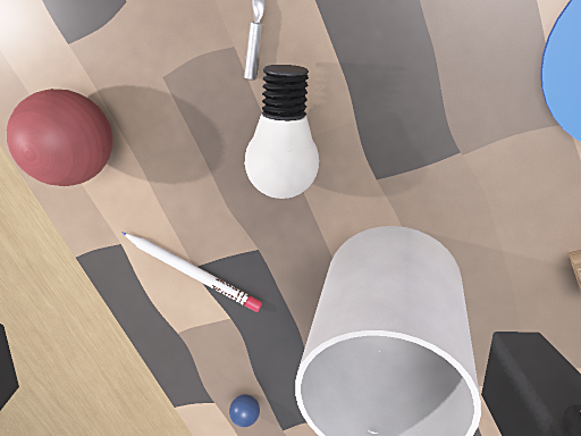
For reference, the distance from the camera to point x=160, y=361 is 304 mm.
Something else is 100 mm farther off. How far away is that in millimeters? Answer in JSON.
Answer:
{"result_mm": 404}
